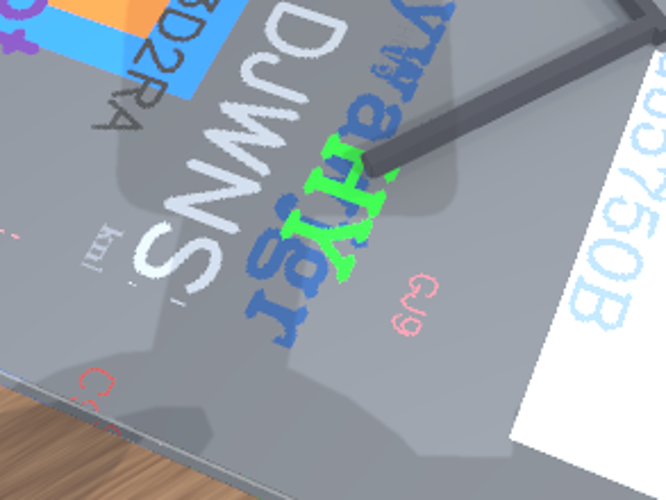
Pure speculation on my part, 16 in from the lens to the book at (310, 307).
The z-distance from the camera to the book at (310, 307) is 7.3 in.
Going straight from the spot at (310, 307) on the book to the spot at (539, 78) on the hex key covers 2.2 in.
